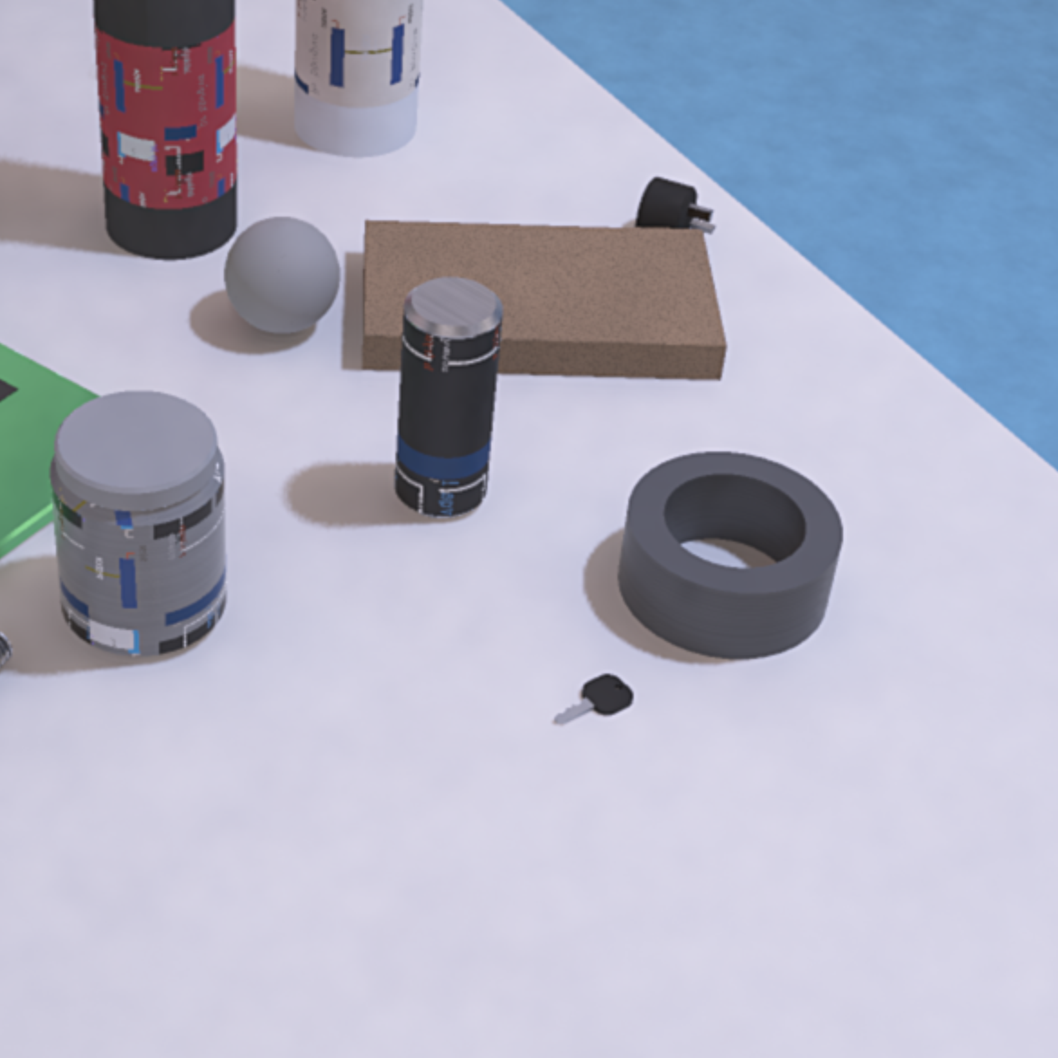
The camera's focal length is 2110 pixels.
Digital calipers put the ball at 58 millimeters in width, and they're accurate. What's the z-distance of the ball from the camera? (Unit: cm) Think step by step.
Physical size ≈ 5.8 cm (your figure)
Opposite edges: (224, 275), (338, 275)
Apparent size = 338 - 224 = 114 px
Distance from the camera = focal length × physical size / apparent size = 2110 × 5.8 / 114 = 107.4 cm
